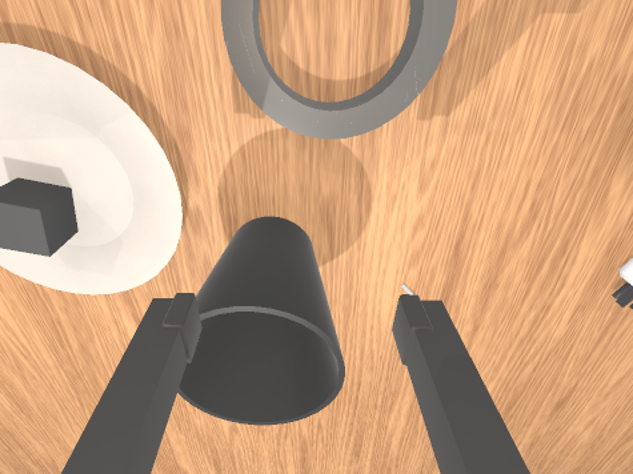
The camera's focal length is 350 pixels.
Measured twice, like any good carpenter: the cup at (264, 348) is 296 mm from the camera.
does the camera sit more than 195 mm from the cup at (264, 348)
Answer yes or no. yes
